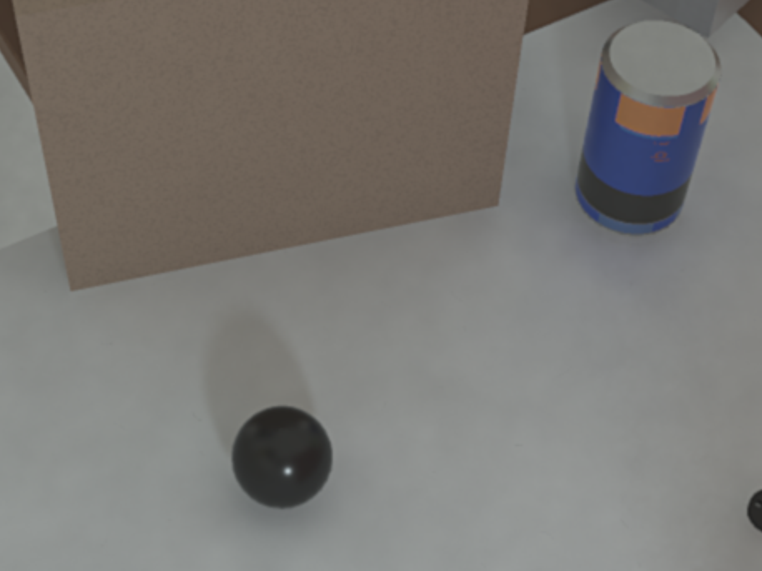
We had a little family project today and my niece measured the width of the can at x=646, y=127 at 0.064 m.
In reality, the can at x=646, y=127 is 0.064 m wide.
